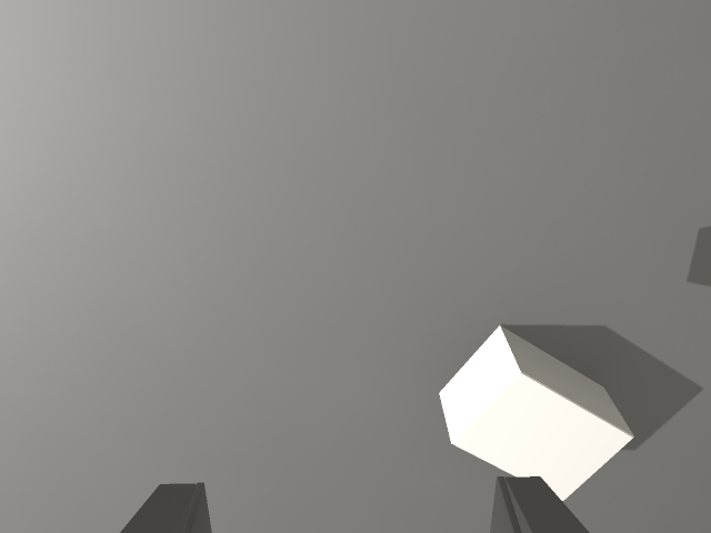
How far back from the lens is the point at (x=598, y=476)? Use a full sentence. Seen from the camera, the point at (x=598, y=476) lies at a depth of 254 millimeters.
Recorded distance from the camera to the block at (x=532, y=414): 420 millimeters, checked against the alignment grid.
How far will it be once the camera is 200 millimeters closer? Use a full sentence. Going by the figure you gave, it's 220 millimeters.
